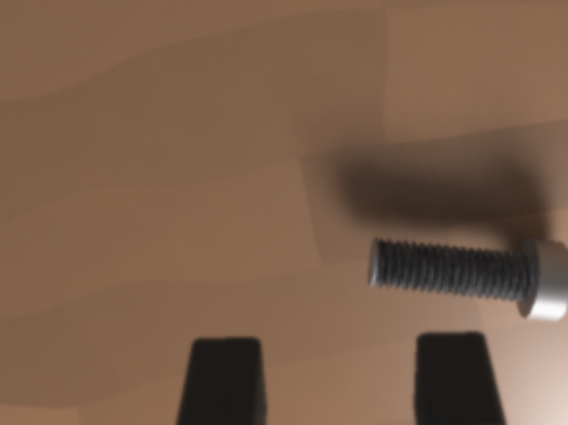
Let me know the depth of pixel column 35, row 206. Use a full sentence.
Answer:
In camera coordinates, pixel column 35, row 206 has a depth of 25.7 cm.
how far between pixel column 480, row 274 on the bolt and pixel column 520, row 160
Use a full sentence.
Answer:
Taking depth into account, pixel column 480, row 274 on the bolt and pixel column 520, row 160 are 3.6 cm apart.
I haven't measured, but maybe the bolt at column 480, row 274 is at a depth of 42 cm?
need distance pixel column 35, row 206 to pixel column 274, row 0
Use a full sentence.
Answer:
The vector from pixel column 35, row 206 to pixel column 274, row 0 has a length of 10.2 cm.
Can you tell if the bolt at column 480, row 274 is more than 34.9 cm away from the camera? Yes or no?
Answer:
no
